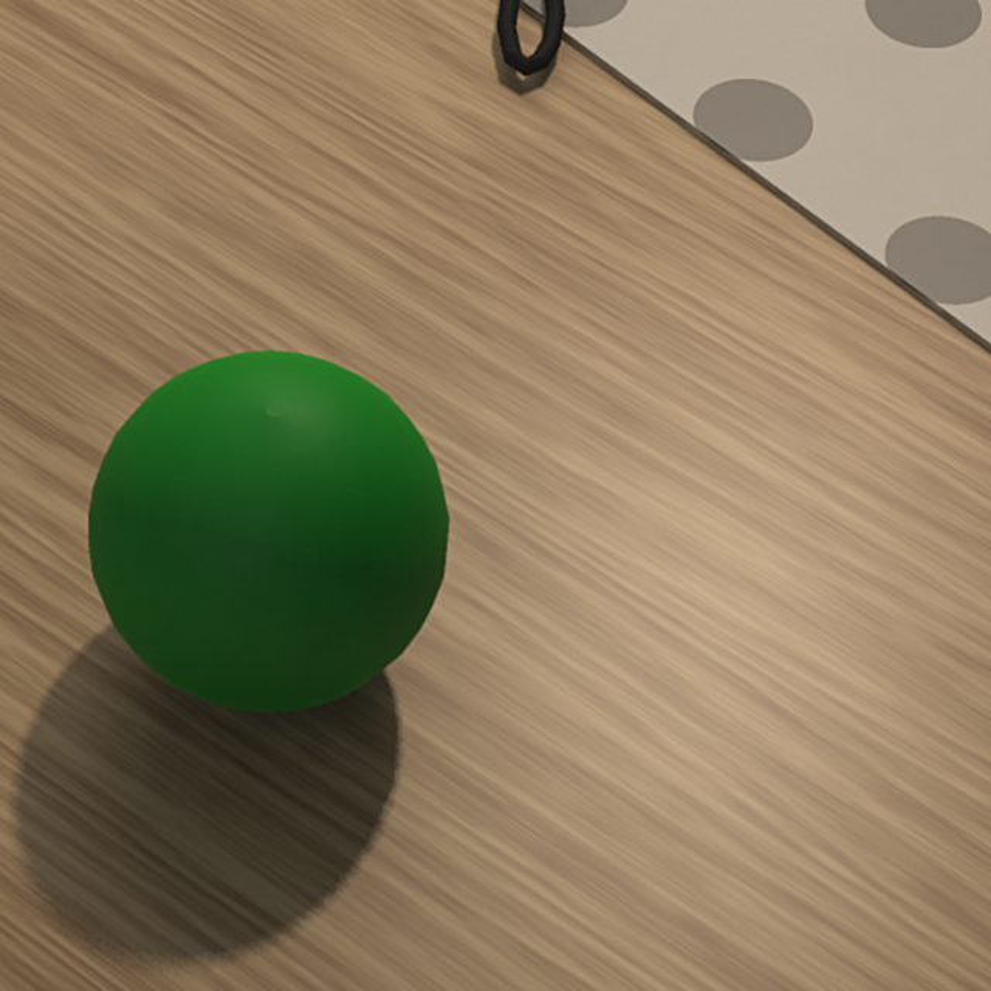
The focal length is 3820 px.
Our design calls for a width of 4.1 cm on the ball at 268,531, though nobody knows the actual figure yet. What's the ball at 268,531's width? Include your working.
Distance ≈ 59.0 cm
Endpoints: (89, 531), (448, 531)
Size in the image = 448 − 89 = 359 px
Physical size = distance × size in the image / focal length = 59.0 × 359 / 3820 = 5.5 cm
